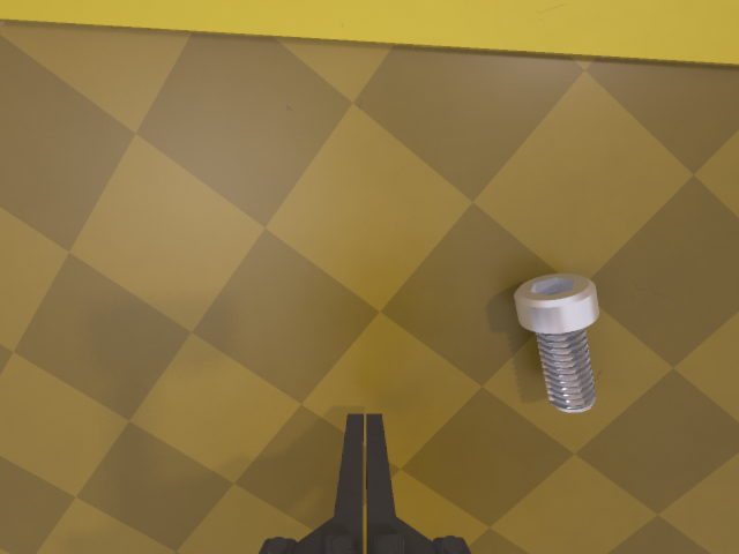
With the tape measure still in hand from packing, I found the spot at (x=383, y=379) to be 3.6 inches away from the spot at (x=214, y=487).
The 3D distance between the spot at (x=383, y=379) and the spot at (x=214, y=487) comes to 3.6 inches.
